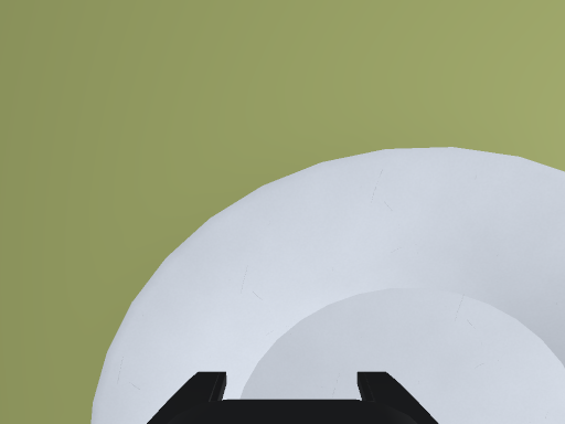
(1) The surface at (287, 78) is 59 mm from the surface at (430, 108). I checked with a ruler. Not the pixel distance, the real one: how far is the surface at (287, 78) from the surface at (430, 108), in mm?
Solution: 59 mm
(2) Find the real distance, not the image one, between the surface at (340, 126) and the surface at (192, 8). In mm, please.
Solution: approx. 76 mm
